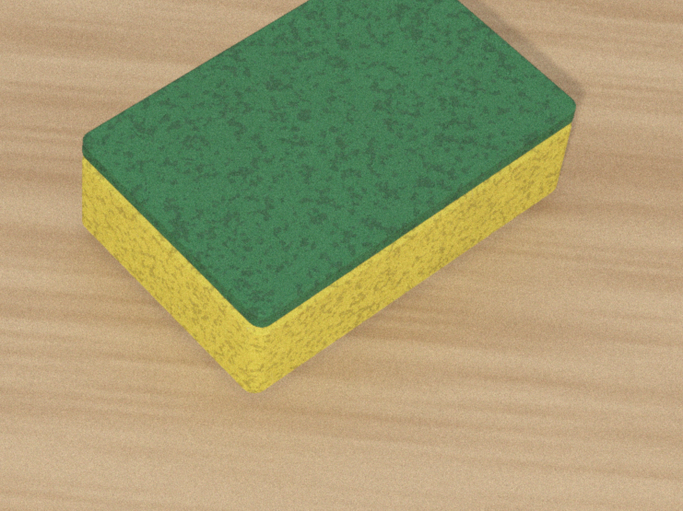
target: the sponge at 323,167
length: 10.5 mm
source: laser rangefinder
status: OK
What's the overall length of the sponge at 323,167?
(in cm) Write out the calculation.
10.5 mm can't be right, so I'll go by the picture.
Distance ≈ 58.0 cm
Opposite edges: (142, 284), (500, 37)
Span in the image = √((500 − 142)² + (284 − 37)²) = 435 px
Focal length ≈ 2450 px
True span = distance × span in the image / focal length = 58.0 × 435 / 2450 = 10.3 cm
